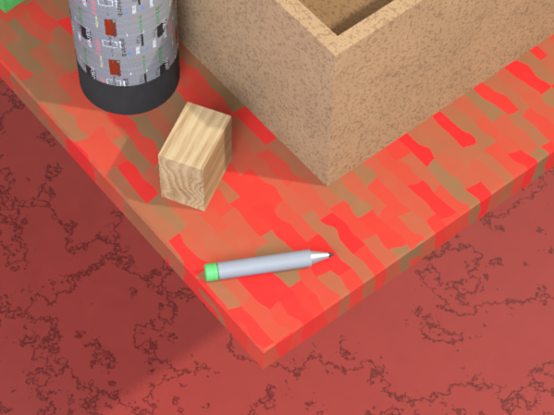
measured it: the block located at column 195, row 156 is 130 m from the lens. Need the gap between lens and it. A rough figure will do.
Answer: I think there's been a mix-up: it looks like 131 cm, not 130 m.
